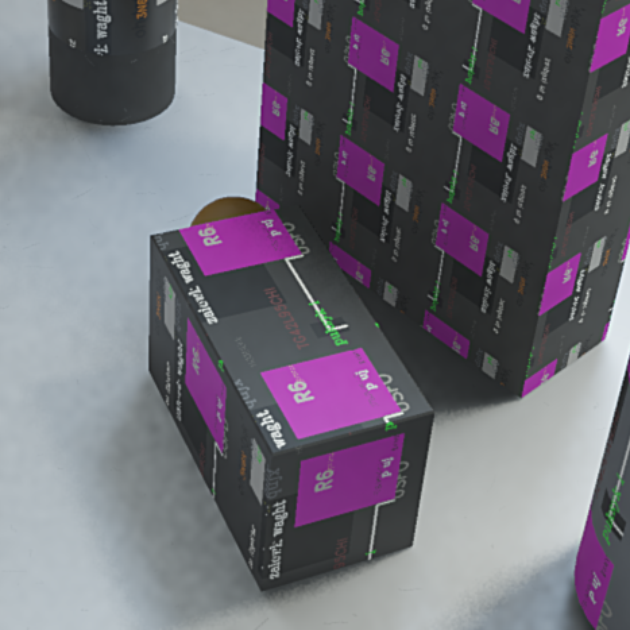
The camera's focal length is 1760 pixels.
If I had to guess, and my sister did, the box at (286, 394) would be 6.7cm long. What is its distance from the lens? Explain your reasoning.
True size ≈ 14.1 cm
Edges: (206, 225), (375, 557)
Size in pixels = √((375 - 206)² + (557 - 225)²) = 373 px
Depth = focal length × true size / size in pixels = 1760 × 14.1 / 373 = 66.5 cm
